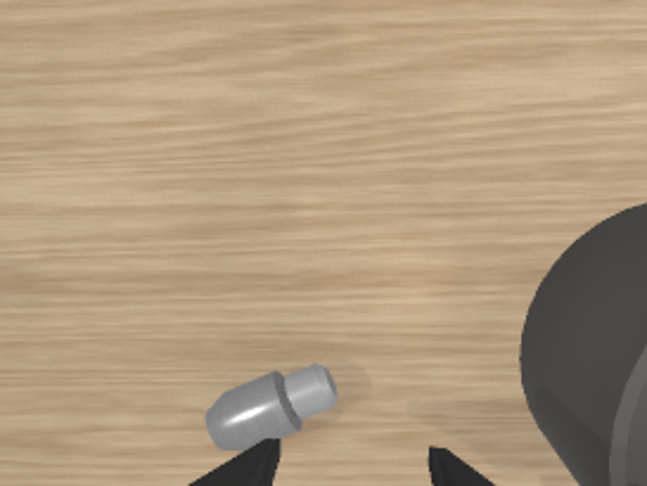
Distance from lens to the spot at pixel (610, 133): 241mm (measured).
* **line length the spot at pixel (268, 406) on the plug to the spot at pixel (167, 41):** 133mm
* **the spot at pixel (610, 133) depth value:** 241mm
